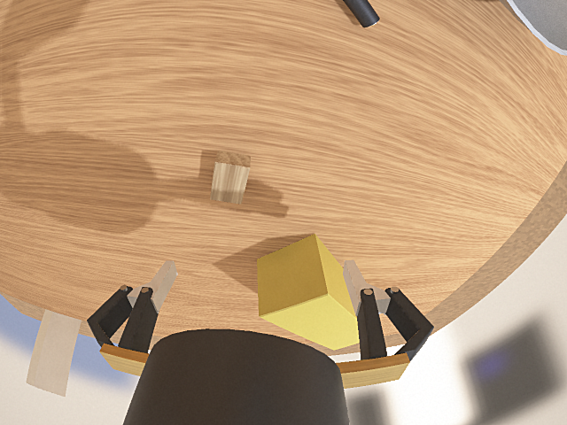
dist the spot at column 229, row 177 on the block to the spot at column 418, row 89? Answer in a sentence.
From the spot at column 229, row 177 on the block to the spot at column 418, row 89 it is 12.8 centimeters.

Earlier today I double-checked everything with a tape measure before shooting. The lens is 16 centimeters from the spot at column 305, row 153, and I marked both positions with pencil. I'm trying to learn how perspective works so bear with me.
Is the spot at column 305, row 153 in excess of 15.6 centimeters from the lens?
yes

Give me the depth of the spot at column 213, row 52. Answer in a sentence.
Along the camera's viewing axis, the spot at column 213, row 52 is 11 centimeters out.

